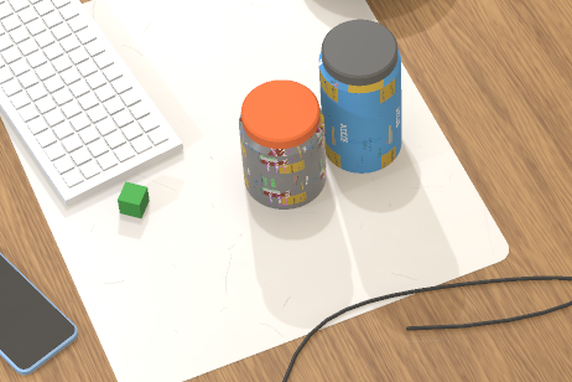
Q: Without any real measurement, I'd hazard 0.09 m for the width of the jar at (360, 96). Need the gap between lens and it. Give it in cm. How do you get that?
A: Real size ~ 7.5 cm
Opposite edges: (321, 97), (401, 96)
Size in the image = sqrt((401 - 321)**2 + (97 - 96)**2) = 80 px
Focal length ~ 2350 px
Depth = focal length * real size / size in the image = 2350 * 7.5 / 80 = 220.3 cm
